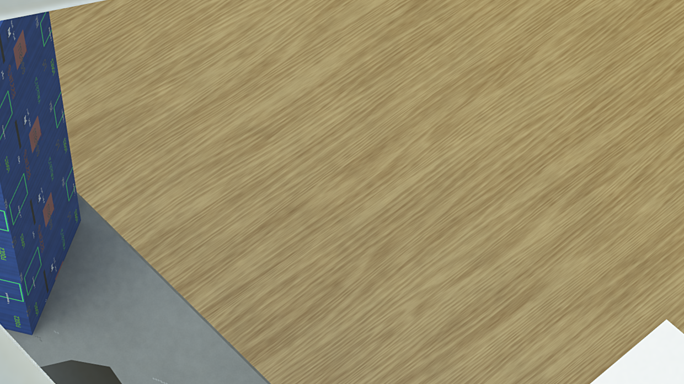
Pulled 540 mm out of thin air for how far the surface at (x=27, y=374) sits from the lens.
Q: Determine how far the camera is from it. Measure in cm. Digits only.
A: 49.3
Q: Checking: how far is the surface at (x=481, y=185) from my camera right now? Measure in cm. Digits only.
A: 203.9
